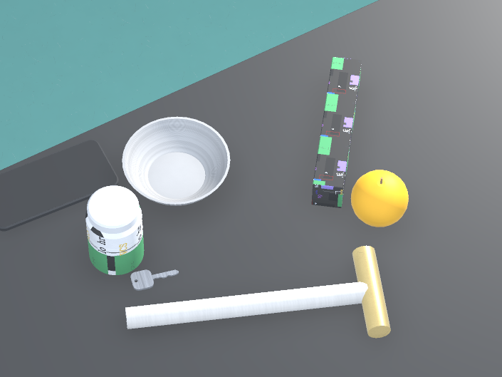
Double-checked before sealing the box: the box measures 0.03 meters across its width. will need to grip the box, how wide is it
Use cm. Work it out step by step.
Real size ≈ 3.0 cm, as given
No estimate is needed, so the answer is 3.0 cm.
